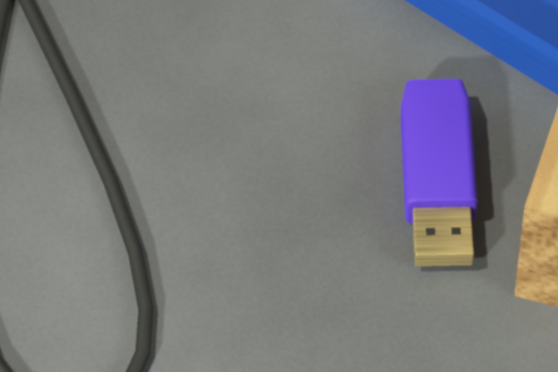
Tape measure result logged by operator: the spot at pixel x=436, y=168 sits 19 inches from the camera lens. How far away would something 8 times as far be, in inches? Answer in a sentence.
It works out to 152 inches.

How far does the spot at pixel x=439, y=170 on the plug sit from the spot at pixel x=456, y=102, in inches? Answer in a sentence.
Going straight from the spot at pixel x=439, y=170 on the plug to the spot at pixel x=456, y=102 covers 0.7 inches.

